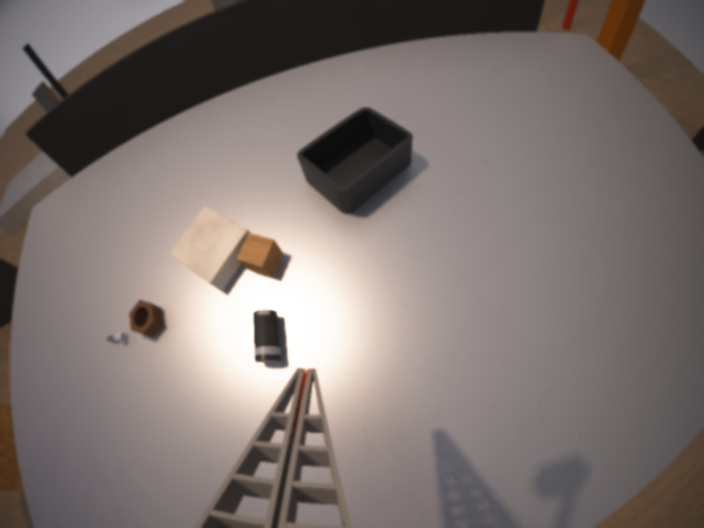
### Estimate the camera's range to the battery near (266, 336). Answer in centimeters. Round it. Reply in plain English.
The camera sees the battery near (266, 336) at a depth of 29 centimeters.

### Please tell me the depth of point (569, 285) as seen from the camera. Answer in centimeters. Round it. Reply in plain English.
Relative to the camera, point (569, 285) sits at a depth of 30 centimeters.

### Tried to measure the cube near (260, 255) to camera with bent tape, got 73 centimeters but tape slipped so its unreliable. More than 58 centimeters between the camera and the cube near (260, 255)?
no

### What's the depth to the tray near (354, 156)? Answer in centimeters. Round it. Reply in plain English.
The tray near (354, 156) is at a depth of 39 centimeters.

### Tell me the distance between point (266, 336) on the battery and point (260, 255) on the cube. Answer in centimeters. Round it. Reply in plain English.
From point (266, 336) on the battery to point (260, 255) on the cube it is 8 centimeters.

